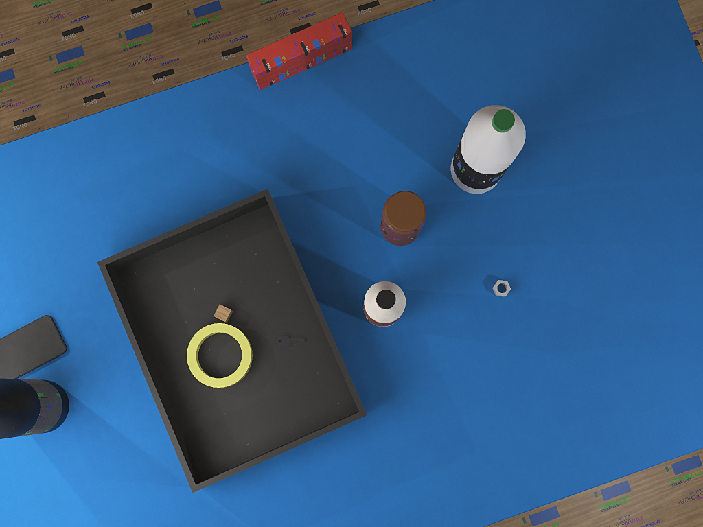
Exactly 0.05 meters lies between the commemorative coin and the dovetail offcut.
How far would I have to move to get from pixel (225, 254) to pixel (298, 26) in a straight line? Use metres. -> 1.12 meters.
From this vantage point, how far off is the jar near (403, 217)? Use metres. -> 1.54 meters.
